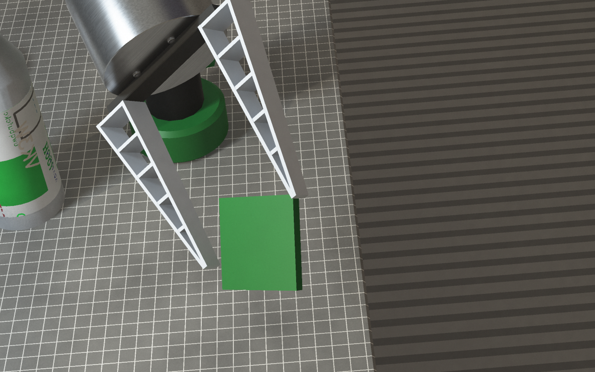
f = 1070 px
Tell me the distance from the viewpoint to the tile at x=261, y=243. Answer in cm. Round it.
Somewhere near 61 cm.
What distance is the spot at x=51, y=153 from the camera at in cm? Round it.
Around 84 cm.
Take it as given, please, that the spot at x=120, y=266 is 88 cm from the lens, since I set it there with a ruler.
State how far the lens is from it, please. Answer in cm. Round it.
The depth is 88 cm.
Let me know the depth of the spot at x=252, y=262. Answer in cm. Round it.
Depth: 66 cm.
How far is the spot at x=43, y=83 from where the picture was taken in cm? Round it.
107 cm from the camera.
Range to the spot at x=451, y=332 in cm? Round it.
The depth is 189 cm.
